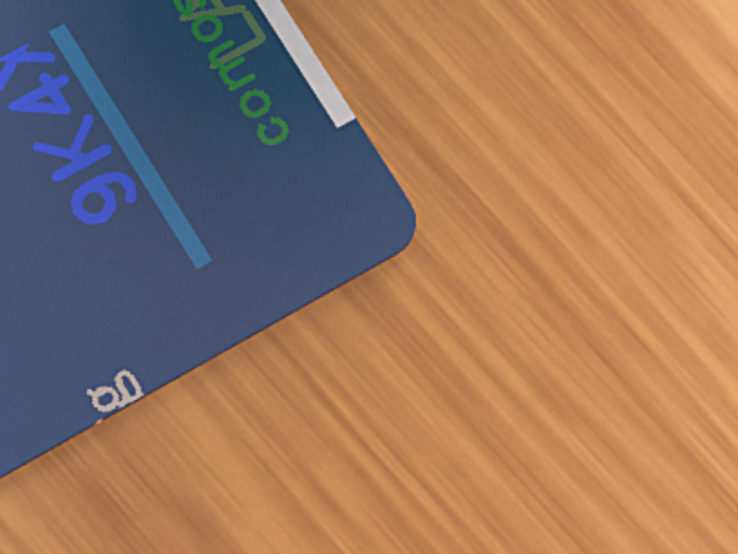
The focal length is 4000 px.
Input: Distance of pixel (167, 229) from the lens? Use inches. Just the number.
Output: 13.8
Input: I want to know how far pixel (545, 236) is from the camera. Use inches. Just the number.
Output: 13.9
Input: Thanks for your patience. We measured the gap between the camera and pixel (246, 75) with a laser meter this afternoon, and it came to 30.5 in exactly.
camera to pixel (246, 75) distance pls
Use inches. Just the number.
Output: 30.5
